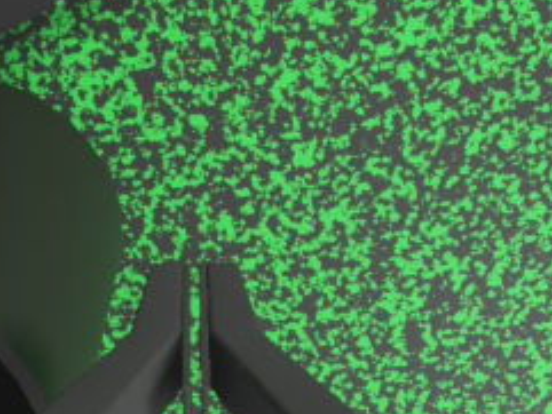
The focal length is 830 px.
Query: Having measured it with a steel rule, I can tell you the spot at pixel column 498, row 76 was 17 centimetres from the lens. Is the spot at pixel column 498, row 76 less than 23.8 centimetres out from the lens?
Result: Yes.
